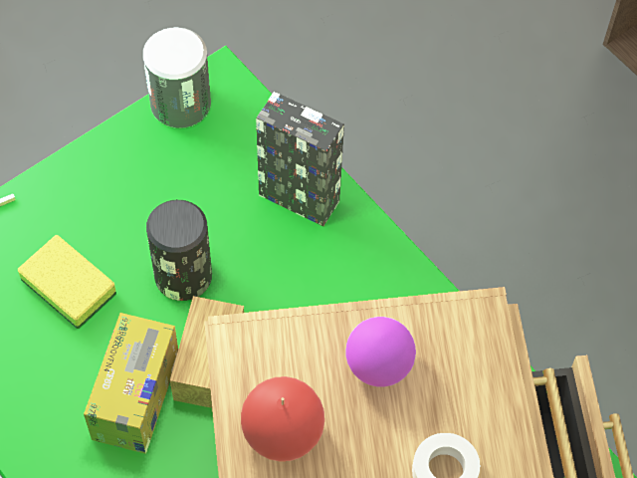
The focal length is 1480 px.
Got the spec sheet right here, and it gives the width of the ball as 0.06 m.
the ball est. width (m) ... 0.06
